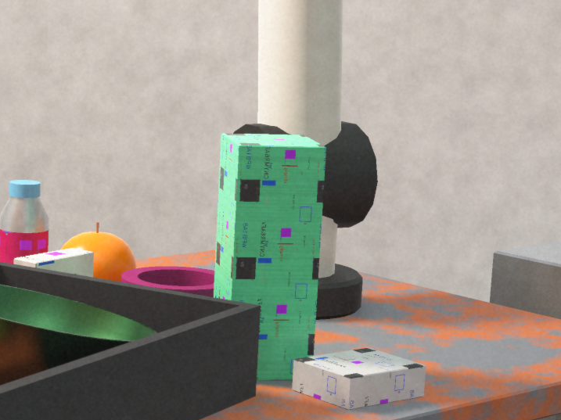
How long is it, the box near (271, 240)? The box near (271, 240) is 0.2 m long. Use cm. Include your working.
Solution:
Physical size = 20.0 cm, as given
No estimate is needed, so the answer is 20.0 cm.
